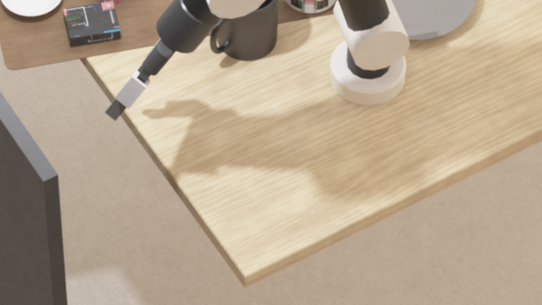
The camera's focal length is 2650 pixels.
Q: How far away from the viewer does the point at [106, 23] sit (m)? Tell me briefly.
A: 3.85 m.
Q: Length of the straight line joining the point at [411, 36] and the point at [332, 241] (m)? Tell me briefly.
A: About 0.36 m apart.
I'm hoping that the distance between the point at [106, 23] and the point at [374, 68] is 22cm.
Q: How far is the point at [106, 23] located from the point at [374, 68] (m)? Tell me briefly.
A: My estimate is 0.4 m.
